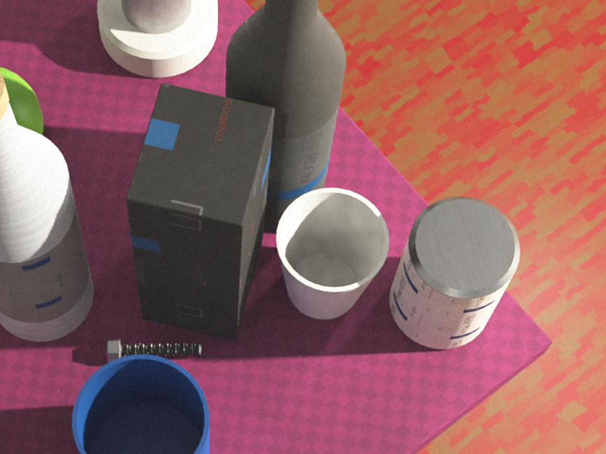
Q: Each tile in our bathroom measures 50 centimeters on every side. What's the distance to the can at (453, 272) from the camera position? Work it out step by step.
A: Real size ~ 7.1 cm
Edges: (404, 248), (500, 297)
Size in pixels = sqrt((500 - 404)**2 + (297 - 248)**2) = 108 px
Focal length ~ 1360 px
Distance = focal length * real size / size in pixels = 1360 * 7.1 / 108 = 89.4 cm
